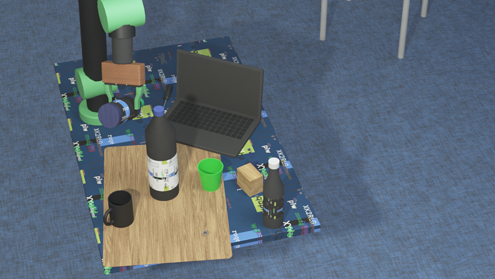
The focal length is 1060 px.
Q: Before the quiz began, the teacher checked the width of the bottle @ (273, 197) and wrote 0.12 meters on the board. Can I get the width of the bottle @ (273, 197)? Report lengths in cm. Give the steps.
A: Actual size = 12.0 cm (from the question)
So the width is 12.0 cm.
